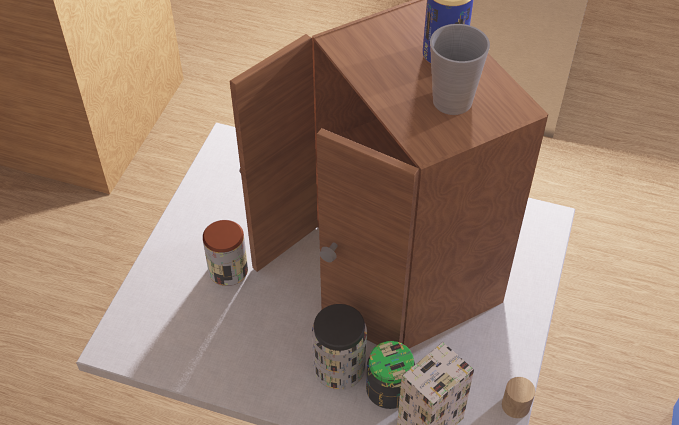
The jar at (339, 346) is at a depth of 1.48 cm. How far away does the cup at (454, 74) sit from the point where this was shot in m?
1.26 m
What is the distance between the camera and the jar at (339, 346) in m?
Roughly 1.48 m. The 1.48 cm figure must have the wrong number or unit.
